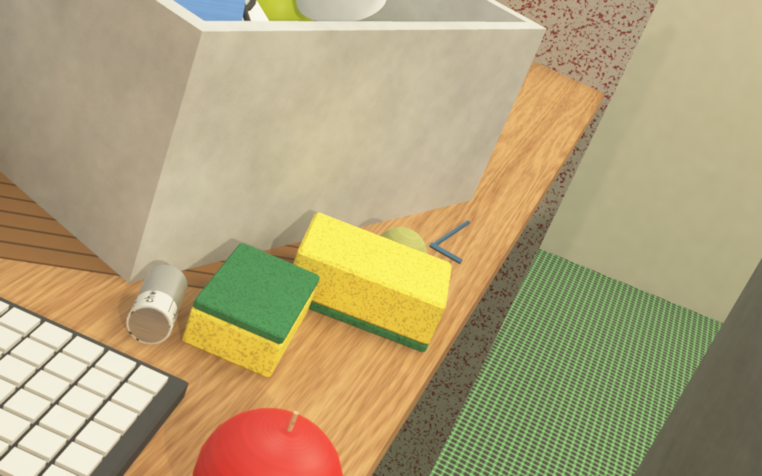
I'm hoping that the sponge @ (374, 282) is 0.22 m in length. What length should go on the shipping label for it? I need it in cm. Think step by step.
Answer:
Distance from the camera ≈ 70.0 cm
Opposite edges: (296, 254), (443, 310)
Apparent size = √((443 − 296)² + (310 − 254)²) = 157 px
Focal length ≈ 1070 px
Physical size = distance from the camera × apparent size ÷ focal length = 70.0 × 157 ÷ 1070 = 10.3 cm
